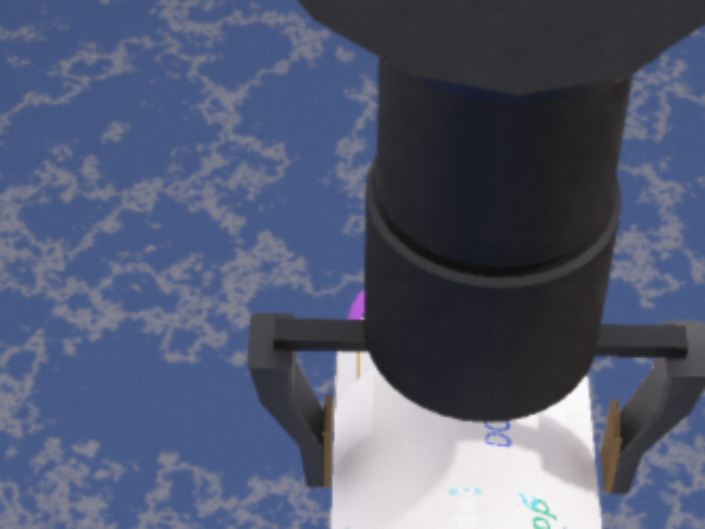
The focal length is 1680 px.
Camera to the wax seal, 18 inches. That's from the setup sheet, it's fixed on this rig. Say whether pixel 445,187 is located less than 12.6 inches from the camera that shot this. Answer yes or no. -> No.
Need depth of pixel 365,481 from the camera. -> ~21 inches.
